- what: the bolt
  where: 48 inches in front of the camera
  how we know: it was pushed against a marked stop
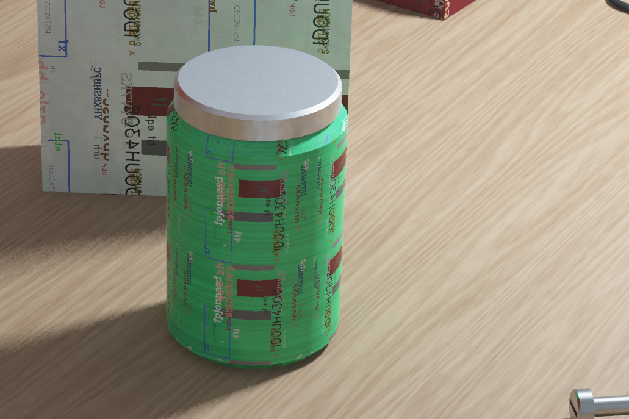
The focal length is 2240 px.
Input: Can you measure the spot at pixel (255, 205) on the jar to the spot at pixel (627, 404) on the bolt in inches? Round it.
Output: The straight-line distance between the spot at pixel (255, 205) on the jar and the spot at pixel (627, 404) on the bolt is 9 inches.
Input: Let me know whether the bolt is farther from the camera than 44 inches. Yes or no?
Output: yes
